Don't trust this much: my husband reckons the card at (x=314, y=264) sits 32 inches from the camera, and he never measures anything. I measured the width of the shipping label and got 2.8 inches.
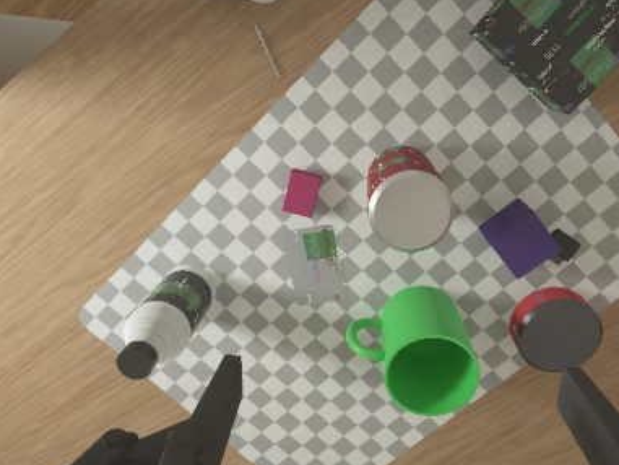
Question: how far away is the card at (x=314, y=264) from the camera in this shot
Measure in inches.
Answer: Looks like 21.6 inches.

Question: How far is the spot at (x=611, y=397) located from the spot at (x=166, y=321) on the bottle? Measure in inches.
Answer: I'd say 19.2 inches.

